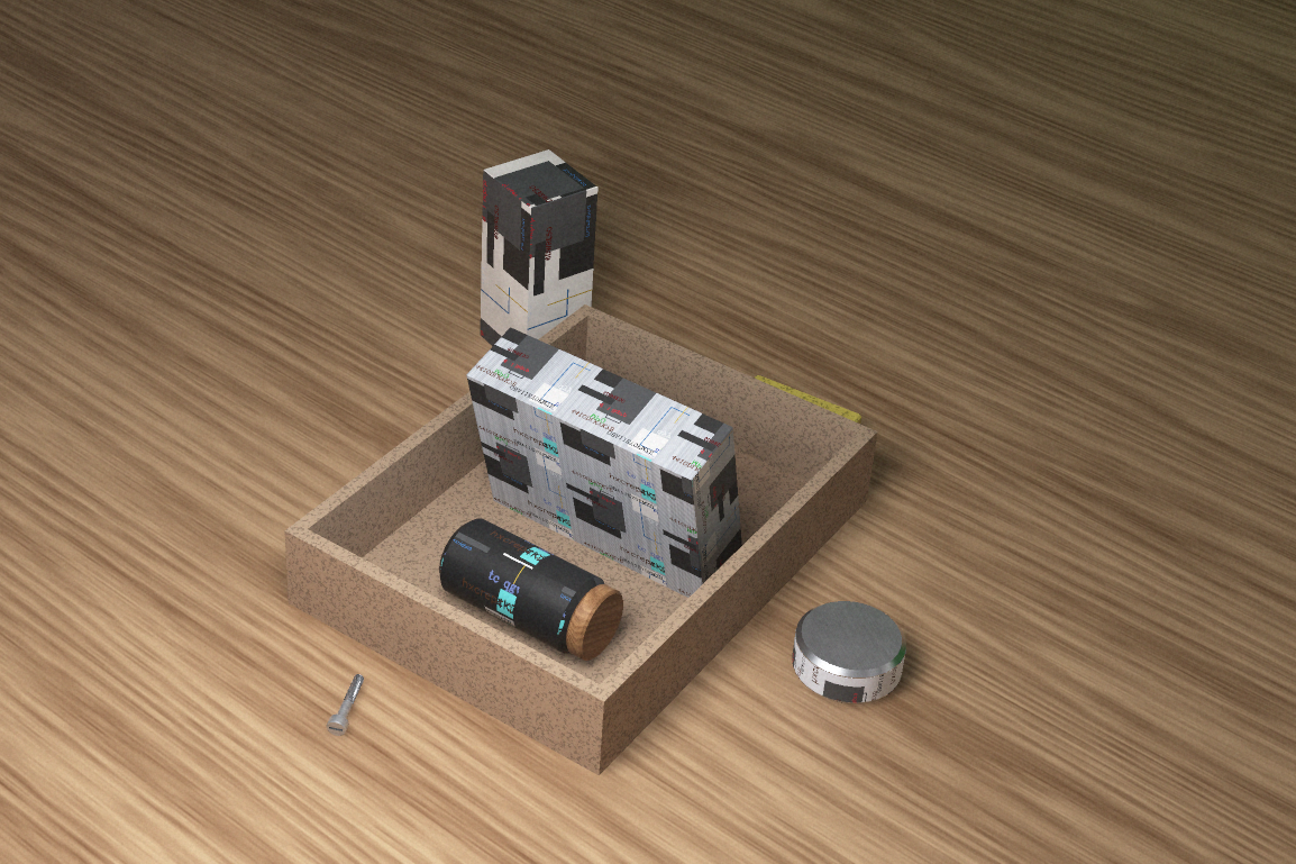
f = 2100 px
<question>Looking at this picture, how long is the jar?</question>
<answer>About 0.5 ft</answer>
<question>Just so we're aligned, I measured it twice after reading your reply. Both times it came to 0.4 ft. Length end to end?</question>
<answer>0.4 ft</answer>
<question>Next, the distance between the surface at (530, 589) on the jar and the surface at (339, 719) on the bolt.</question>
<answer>About 0.5 ft</answer>
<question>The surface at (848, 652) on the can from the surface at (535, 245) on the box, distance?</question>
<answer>About 1.3 ft</answer>
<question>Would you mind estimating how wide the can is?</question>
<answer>About 0.2 ft</answer>
